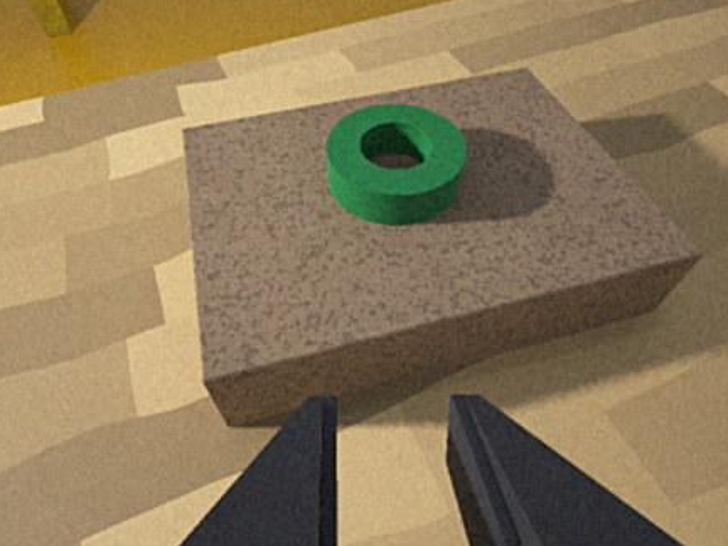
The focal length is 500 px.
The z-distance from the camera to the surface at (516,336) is 218 mm.
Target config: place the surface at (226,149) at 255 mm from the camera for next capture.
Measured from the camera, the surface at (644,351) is 232 mm away.
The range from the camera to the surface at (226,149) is 240 mm.
